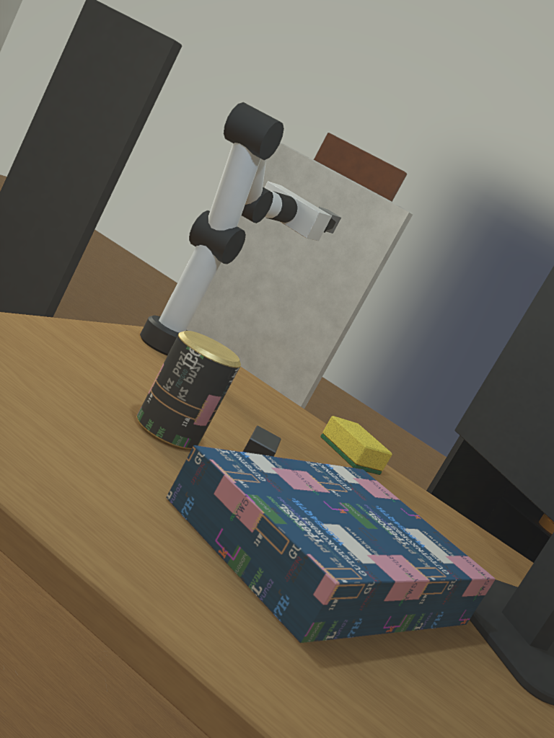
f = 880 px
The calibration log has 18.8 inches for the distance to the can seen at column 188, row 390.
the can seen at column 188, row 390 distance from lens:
18.8 inches.
